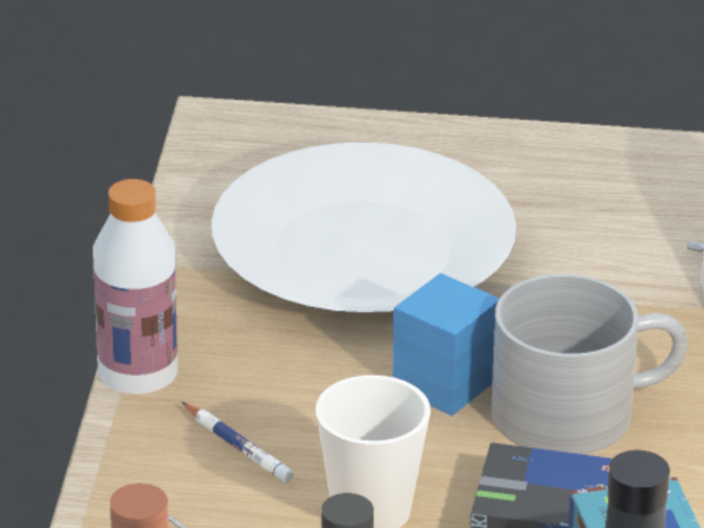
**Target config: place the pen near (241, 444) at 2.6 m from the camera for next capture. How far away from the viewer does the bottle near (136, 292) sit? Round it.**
~2.2 m

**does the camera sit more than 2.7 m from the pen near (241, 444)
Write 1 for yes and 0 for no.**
0

